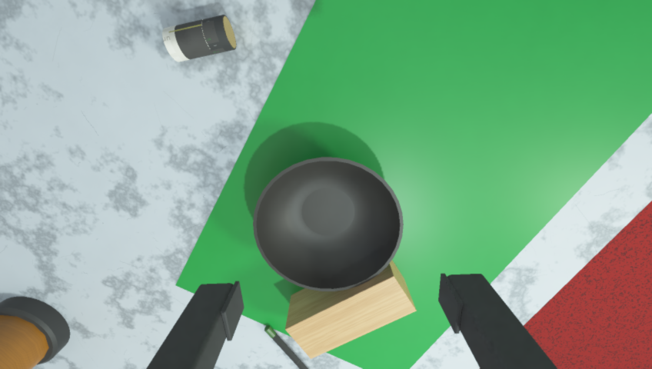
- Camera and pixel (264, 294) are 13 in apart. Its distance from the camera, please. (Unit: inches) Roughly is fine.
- 13 in
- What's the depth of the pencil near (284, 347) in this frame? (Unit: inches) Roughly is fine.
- 14 in
